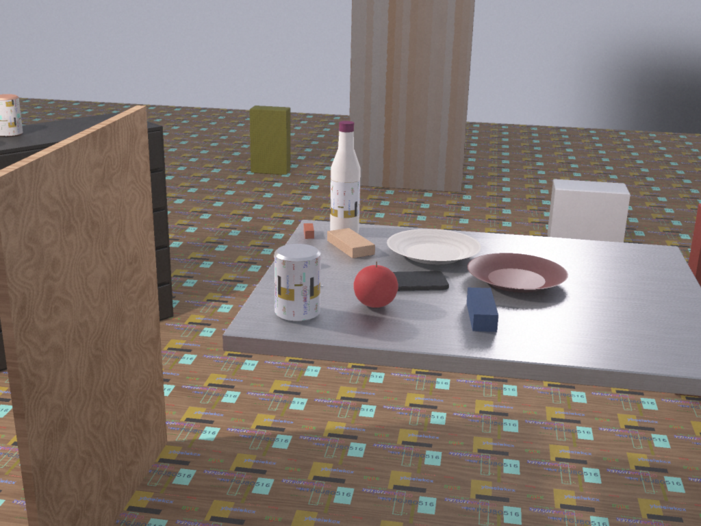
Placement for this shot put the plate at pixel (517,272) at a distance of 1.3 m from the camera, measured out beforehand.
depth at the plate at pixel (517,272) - 1.3 m
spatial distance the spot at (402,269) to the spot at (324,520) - 0.5 m
